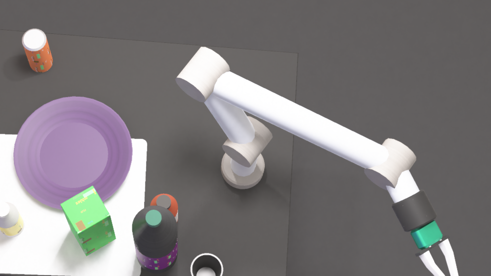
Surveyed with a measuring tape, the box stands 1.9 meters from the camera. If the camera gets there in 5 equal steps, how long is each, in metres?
That would be 0.38 meters.
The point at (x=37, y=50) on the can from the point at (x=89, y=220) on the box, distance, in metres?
0.38 meters
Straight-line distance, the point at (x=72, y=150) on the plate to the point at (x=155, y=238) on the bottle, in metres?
I get 0.37 meters.
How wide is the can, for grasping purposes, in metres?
0.05 meters
